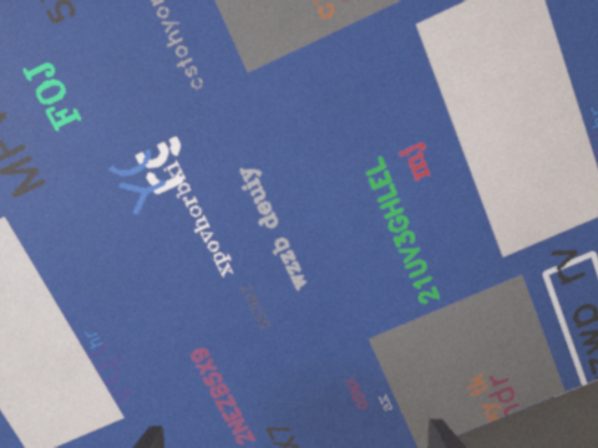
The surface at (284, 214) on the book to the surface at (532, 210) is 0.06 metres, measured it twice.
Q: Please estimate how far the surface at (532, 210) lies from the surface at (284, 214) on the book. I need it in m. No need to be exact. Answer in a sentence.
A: In the real scene, the surface at (284, 214) on the book and the surface at (532, 210) are separated by 0.06 metres, point to point.
